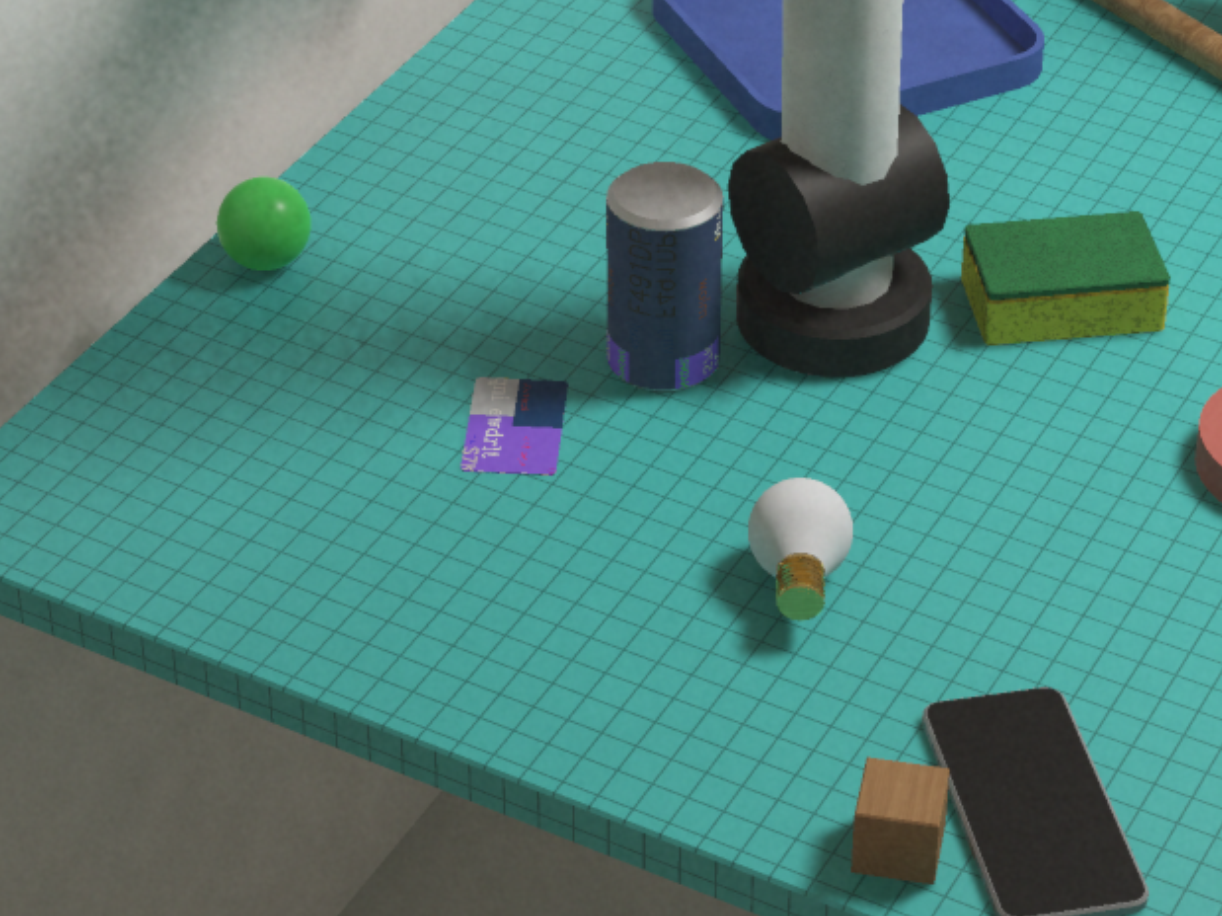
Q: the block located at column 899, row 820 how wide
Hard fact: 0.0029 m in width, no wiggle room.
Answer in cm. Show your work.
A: 0.0029 m can't be right, so I'll go by the picture.
Depth ~ 166.1 cm
Edges: (854, 814), (944, 827)
Size in the image = sqrt((944 - 854)**2 + (827 - 814)**2) = 91 px
Focal length ~ 3440 px
True size = depth * size in the image / focal length = 166.1 * 91 / 3440 = 4.4 cm
